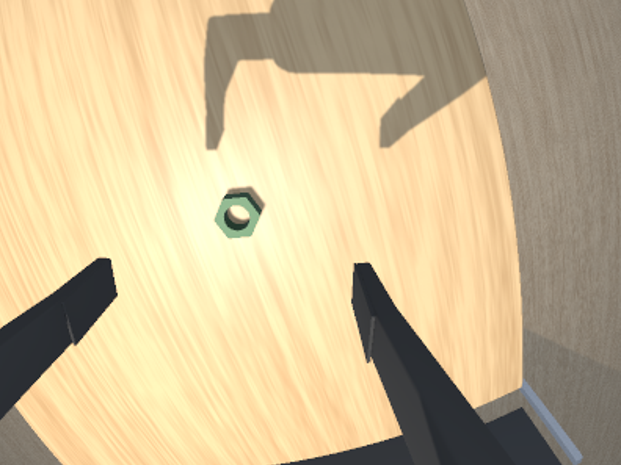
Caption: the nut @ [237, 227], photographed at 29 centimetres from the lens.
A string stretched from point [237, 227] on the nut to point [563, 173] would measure 166 centimetres.
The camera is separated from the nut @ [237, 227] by 29 centimetres.
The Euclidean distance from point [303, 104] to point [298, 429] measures 33 centimetres.
